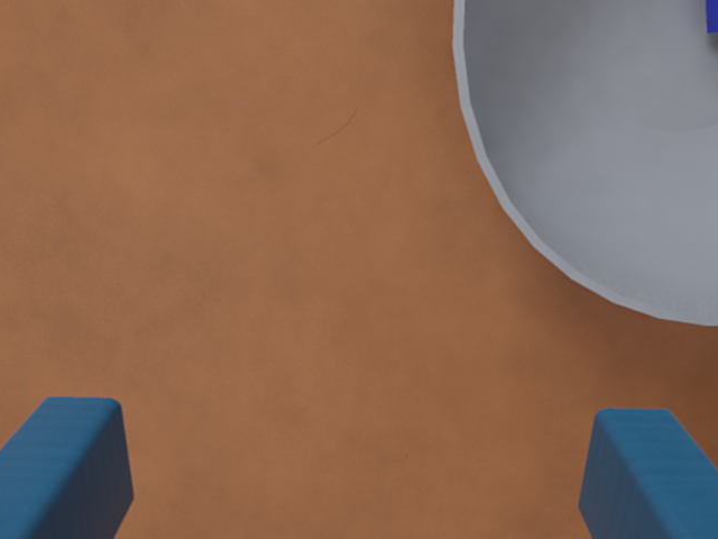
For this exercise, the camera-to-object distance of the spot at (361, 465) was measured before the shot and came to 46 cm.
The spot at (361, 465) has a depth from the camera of 46 cm.
